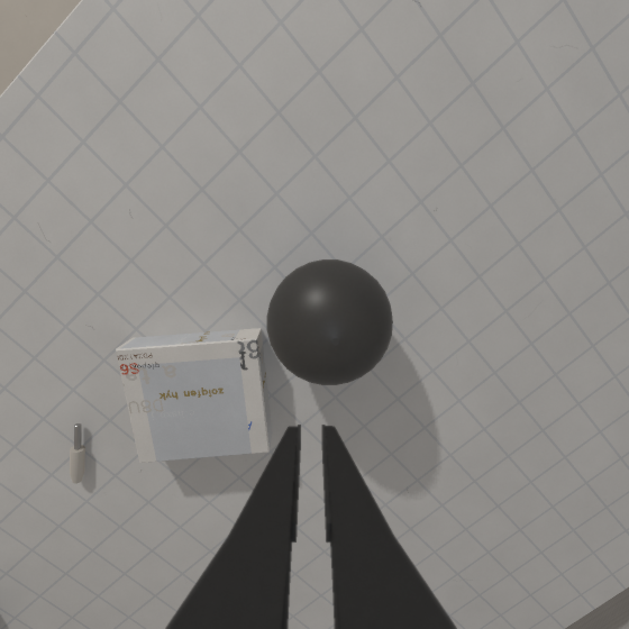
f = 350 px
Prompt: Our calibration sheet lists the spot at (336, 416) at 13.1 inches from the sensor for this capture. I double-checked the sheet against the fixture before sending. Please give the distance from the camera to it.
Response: That's 13.1 inches.

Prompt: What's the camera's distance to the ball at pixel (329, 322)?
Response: The camera is 8.5 inches from the ball at pixel (329, 322).

